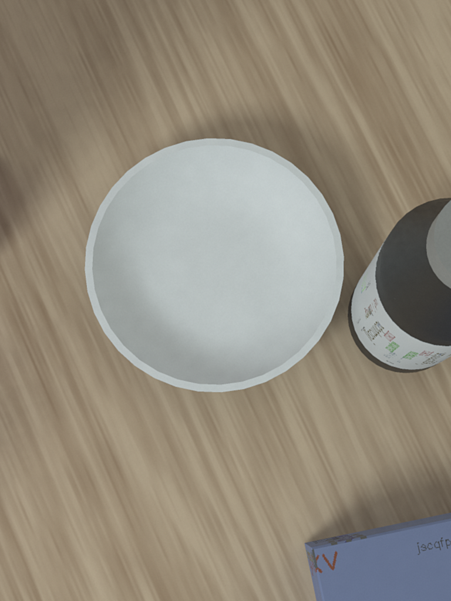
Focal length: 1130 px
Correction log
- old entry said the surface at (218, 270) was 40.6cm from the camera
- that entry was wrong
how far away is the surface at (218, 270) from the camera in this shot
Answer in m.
About 0.479 m.
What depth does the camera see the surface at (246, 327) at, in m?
About 0.475 m.
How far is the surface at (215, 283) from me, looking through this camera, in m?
About 0.478 m.
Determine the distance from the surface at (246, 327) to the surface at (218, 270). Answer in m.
About 0.027 m.
